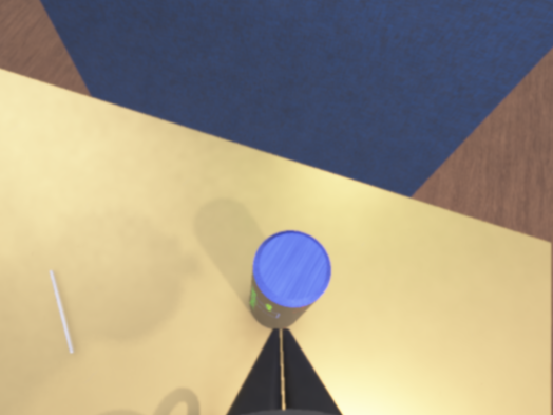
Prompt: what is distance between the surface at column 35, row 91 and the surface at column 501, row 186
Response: About 168.7 cm.

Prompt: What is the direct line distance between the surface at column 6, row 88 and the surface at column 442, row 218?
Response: About 53.9 cm.

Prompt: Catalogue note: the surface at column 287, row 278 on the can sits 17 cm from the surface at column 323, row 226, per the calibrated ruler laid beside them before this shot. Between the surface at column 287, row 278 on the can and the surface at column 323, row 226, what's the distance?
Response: 17 cm.

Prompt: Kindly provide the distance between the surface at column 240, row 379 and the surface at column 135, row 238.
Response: About 17.3 cm.

